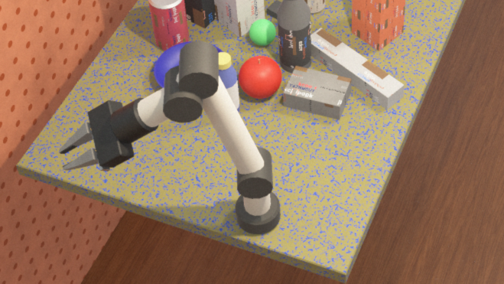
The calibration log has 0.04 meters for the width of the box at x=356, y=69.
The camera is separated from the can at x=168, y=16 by 1.6 meters.
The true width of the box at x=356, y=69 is 0.04 meters.
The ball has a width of 0.04 meters.
